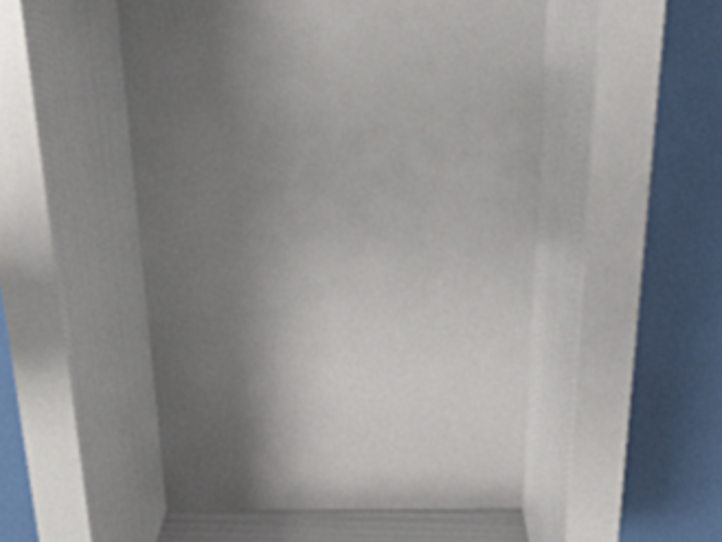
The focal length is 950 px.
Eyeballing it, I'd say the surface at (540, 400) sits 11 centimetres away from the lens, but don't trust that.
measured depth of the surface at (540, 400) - 13.5 centimetres
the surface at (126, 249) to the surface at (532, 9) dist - 6.4 centimetres
